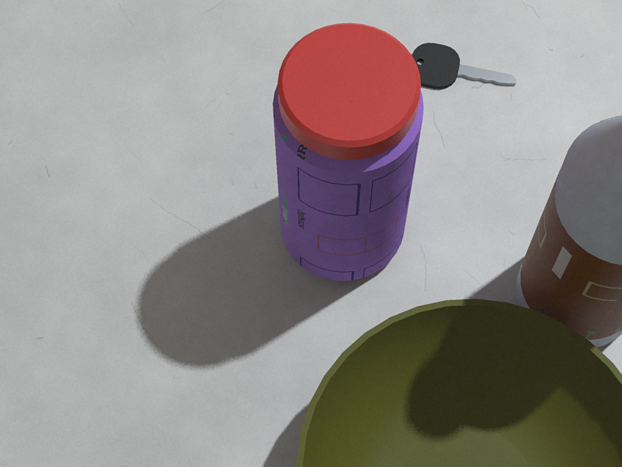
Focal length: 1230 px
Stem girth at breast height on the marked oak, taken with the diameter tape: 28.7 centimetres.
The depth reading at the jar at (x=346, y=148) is 49 centimetres.
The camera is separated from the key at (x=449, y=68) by 66.8 centimetres.
